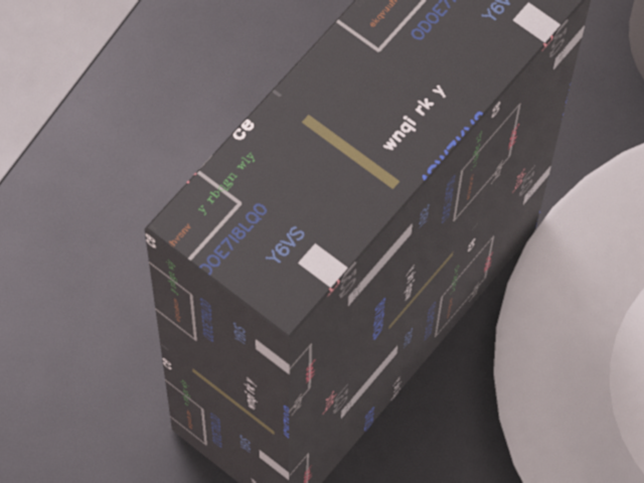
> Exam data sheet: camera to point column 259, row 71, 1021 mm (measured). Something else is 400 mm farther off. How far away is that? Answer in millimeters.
1421 mm
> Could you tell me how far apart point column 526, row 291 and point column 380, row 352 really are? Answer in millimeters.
101 mm
